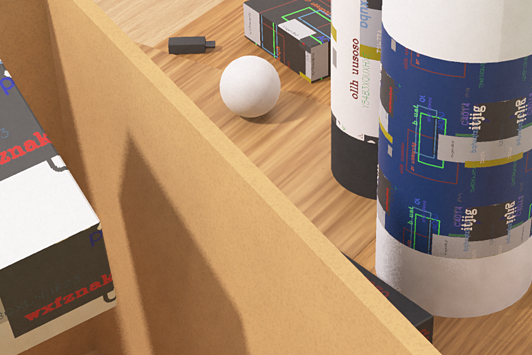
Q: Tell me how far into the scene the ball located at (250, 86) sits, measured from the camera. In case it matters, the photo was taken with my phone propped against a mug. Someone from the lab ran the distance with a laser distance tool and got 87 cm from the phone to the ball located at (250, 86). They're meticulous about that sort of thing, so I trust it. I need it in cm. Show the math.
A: Depth ≈ 87.0 cm (as stated)
No estimate is needed, so the answer is 87.0 cm.
